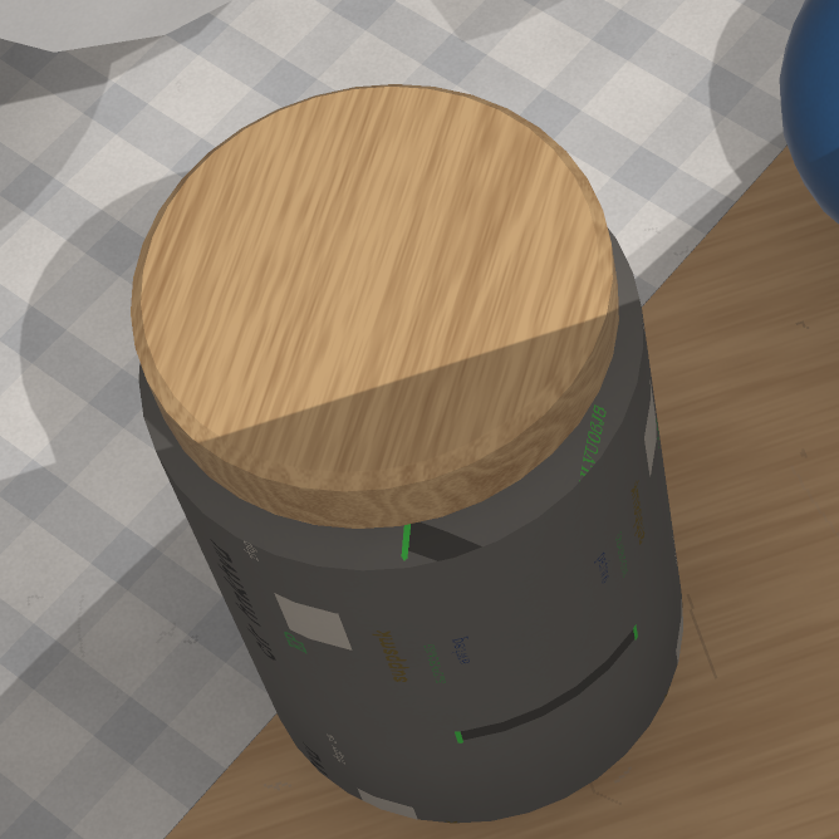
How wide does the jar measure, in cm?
~7.6 cm.
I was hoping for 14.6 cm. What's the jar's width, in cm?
~7.6 cm.
